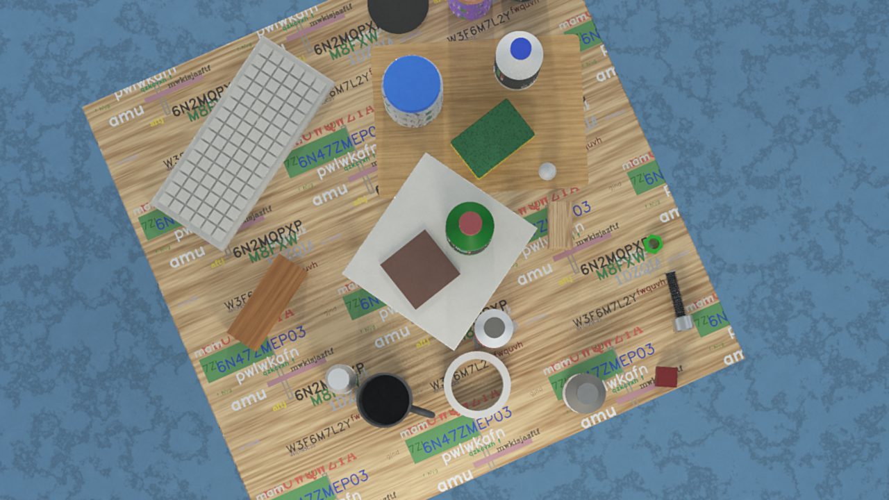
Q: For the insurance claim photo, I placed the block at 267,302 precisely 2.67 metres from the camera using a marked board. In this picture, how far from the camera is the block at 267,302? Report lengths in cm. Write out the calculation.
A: Distance = 267.0 cm (from the question)
Answer: 267.0 cm
